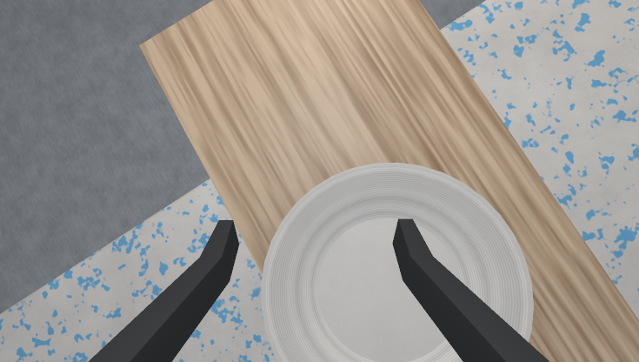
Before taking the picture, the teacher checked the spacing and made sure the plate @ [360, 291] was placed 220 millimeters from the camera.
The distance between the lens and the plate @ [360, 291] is 220 millimeters.
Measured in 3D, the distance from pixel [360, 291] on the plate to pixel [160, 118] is 1029 millimeters.
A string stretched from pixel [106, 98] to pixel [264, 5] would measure 1064 millimeters.
